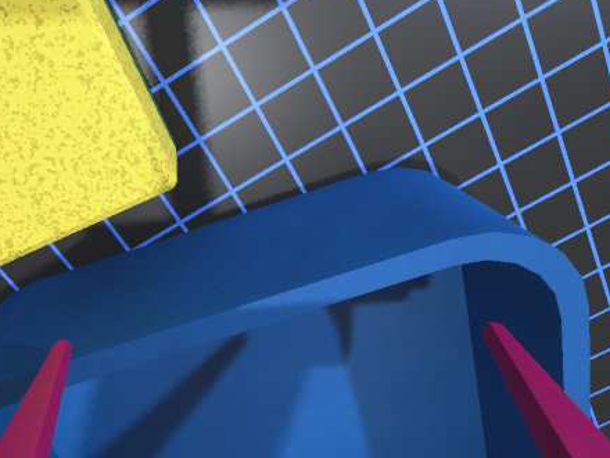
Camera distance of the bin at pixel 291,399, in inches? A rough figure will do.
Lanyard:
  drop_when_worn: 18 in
8
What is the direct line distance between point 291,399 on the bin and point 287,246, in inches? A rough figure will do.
3
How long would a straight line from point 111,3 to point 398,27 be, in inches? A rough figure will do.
3
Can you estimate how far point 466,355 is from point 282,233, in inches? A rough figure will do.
4
